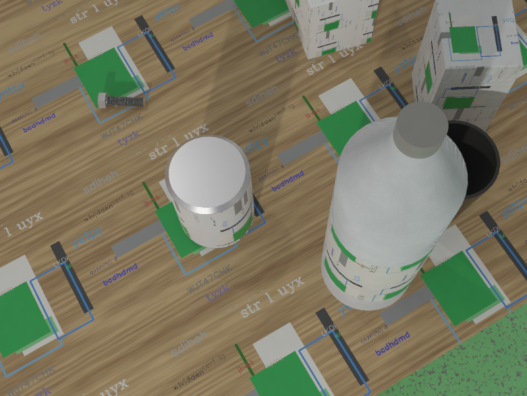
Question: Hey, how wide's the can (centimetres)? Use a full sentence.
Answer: The span of the can from edge to edge is 7 cm.

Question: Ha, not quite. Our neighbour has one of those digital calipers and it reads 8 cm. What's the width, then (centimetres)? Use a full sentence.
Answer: The span of the can from edge to edge is 8 cm.

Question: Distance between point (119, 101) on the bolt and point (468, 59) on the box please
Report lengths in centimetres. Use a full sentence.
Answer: The segment joining point (119, 101) on the bolt and point (468, 59) on the box has a length of 40 cm.

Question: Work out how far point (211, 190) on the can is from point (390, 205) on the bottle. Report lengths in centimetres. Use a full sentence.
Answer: Measured in 3D, the distance from point (211, 190) on the can to point (390, 205) on the bottle is 23 cm.

